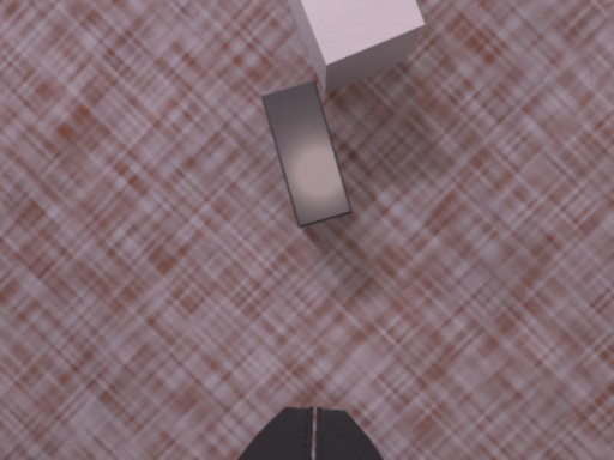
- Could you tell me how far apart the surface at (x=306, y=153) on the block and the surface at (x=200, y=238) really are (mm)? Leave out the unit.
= 61
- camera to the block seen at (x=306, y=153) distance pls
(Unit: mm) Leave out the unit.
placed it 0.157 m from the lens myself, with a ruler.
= 157
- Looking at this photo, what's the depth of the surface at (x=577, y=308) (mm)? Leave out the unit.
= 182
